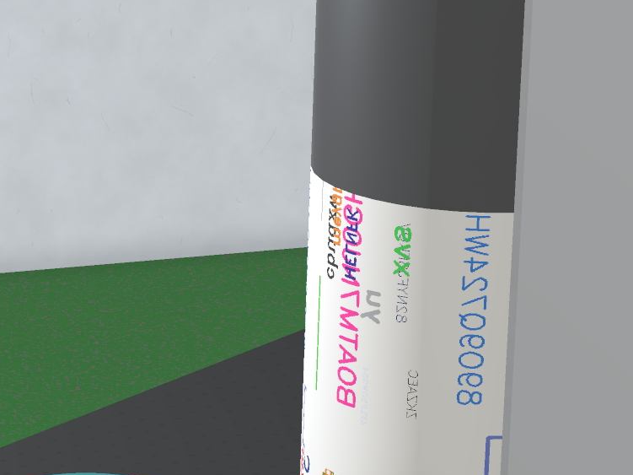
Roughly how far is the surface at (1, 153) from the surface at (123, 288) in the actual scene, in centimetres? approximately 20.3 cm
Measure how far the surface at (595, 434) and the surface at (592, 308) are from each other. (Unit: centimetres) approximately 2.8 cm
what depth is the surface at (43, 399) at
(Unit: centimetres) approximately 315.7 cm
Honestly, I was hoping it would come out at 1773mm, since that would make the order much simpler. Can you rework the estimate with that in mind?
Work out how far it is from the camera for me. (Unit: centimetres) approximately 315.7 cm
